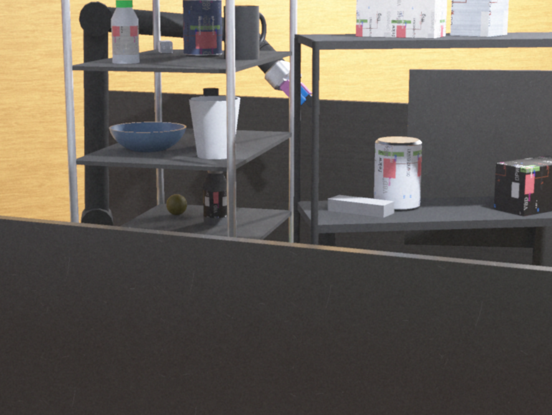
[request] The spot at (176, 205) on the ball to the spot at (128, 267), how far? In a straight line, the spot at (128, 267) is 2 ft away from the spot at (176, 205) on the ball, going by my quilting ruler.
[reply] 2 ft
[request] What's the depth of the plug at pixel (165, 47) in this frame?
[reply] 7.2 ft
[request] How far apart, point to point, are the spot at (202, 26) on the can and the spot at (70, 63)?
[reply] 1 ft
